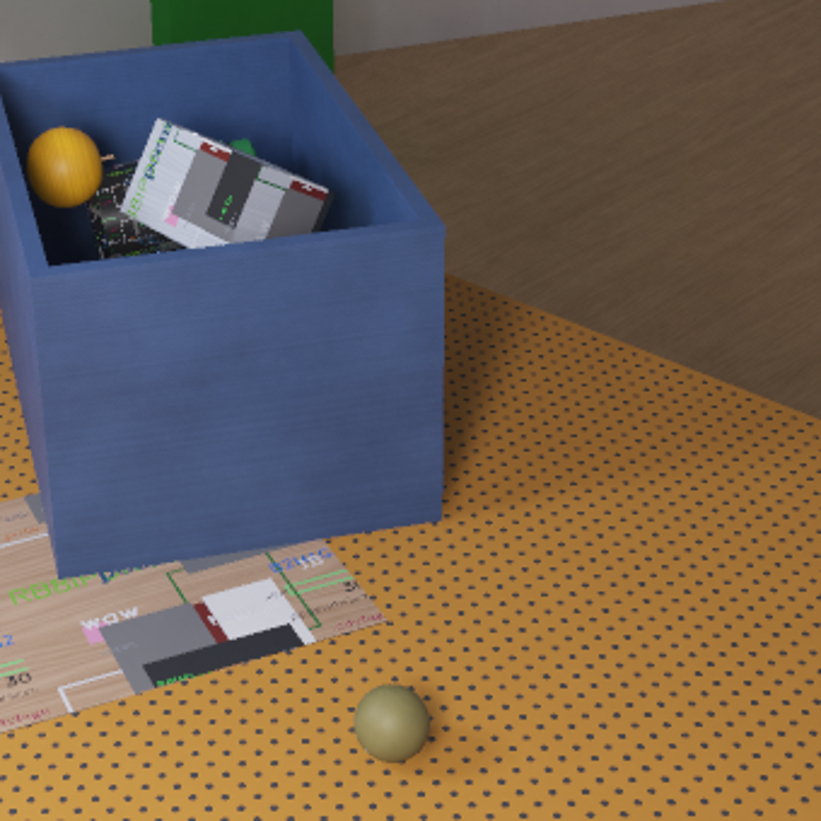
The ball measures 1.6 inches across.
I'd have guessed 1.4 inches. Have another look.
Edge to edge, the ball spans 1.6 inches.
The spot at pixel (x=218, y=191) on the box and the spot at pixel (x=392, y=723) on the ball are 15.5 inches apart.
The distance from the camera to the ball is 41.6 inches.
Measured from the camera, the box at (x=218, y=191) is 51.1 inches away.
